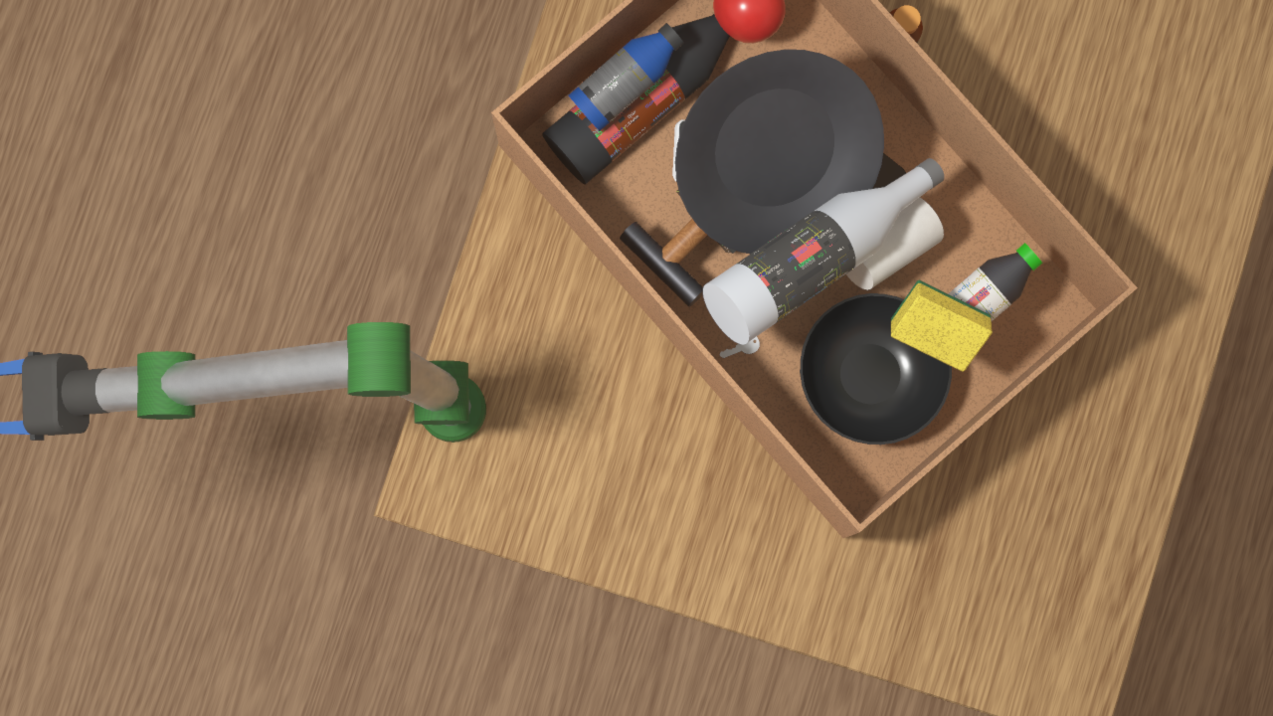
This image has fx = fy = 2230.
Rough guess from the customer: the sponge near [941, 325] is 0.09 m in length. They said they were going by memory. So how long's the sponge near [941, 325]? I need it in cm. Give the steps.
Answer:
Distance from the camera ≈ 239.4 cm
Edges: (900, 305), (982, 346)
Size in the image = √((982 − 900)² + (346 − 305)²) = 92 px
True size = distance from the camera × size in the image / focal length = 239.4 × 92 / 2230 = 9.9 cm
